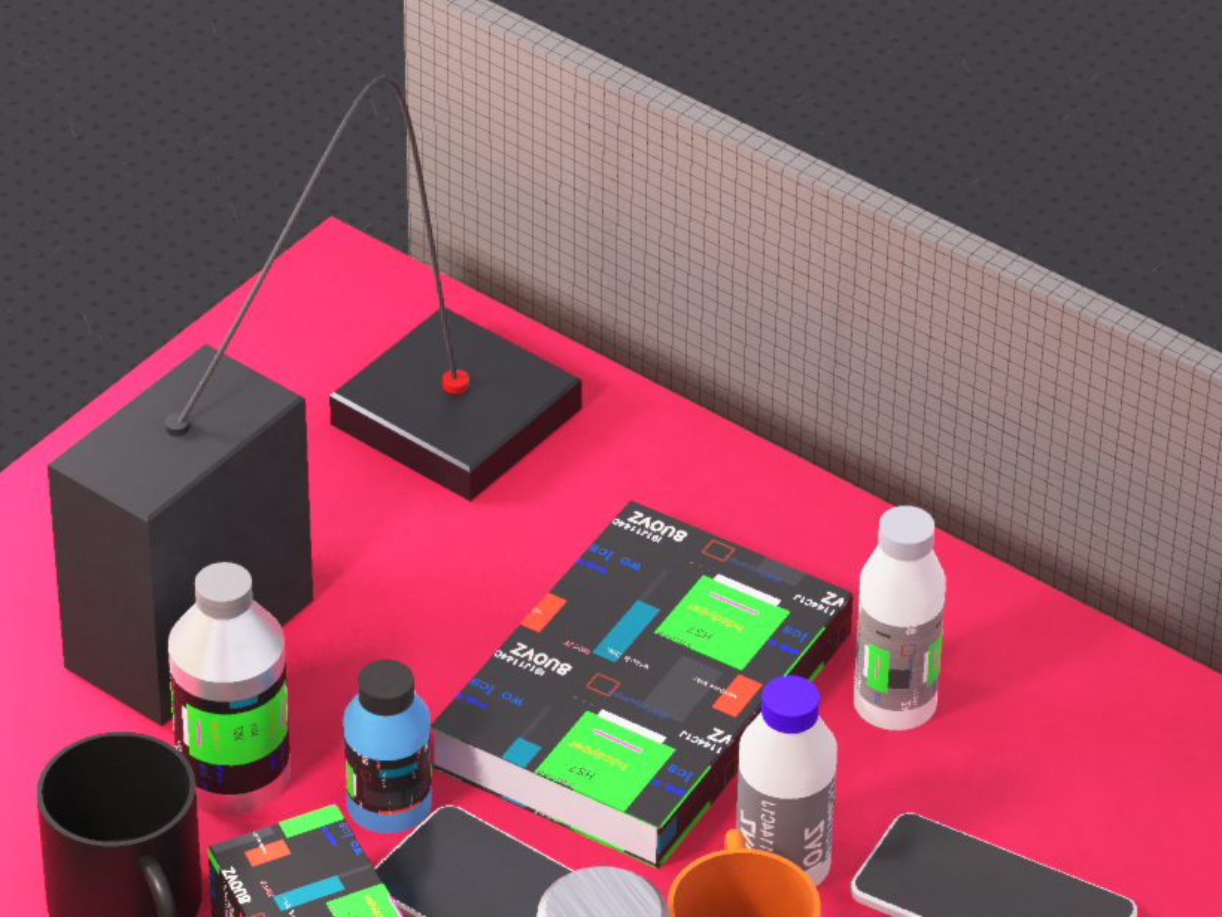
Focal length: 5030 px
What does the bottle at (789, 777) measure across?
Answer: 0.05 meters
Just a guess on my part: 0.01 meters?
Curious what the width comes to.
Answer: 0.05 meters
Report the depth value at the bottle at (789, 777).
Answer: 2.64 meters
